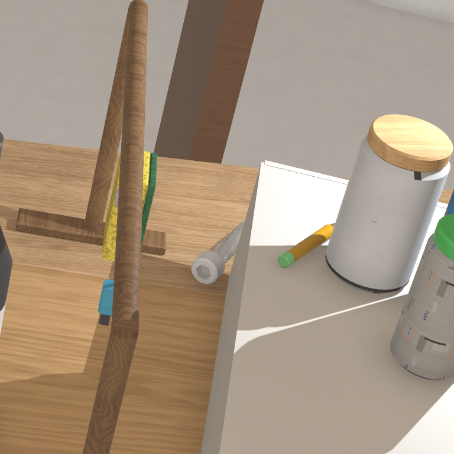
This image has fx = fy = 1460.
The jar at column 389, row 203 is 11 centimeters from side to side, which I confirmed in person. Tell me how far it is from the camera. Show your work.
Actual span ≈ 11.0 cm (as stated)
Endpoints: (345, 190), (431, 218)
Span in pixels = √((431 − 345)² + (218 − 190)²) = 90 px
Distance from the camera = focal length × actual span ÷ span in pixels = 1460 × 11.0 ÷ 90 = 178.4 cm
